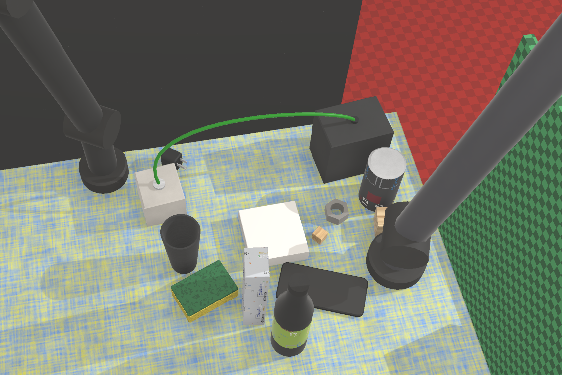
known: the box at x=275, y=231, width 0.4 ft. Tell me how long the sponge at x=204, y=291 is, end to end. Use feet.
0.4 ft

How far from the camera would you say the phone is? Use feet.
5 ft

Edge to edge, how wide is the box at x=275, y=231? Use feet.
0.4 ft

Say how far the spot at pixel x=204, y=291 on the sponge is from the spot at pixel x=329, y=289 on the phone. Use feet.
0.8 ft

